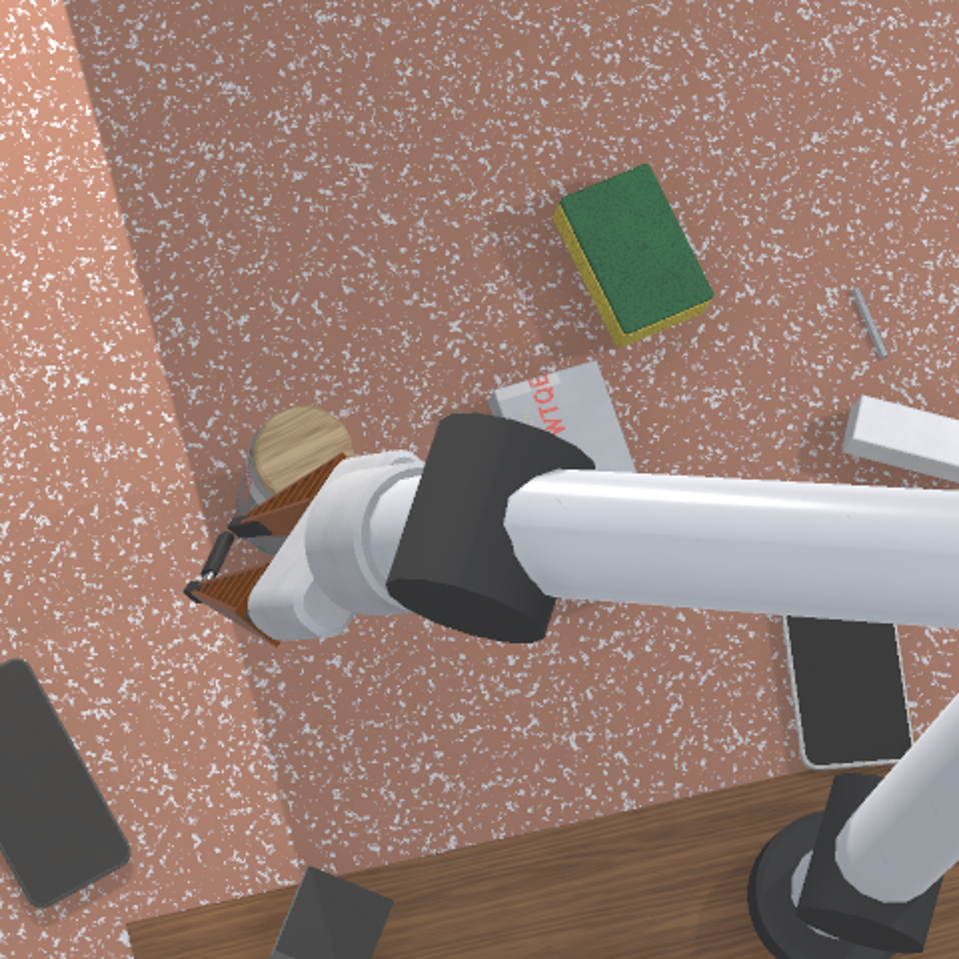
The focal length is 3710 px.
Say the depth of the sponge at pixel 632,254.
Roughly 2.42 m
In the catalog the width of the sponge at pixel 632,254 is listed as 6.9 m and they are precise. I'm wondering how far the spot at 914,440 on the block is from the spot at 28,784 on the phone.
Roughly 0.61 m
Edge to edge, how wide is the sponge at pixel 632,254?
Roughly 0.07 m. The 6.9 m figure must have the wrong number or unit.
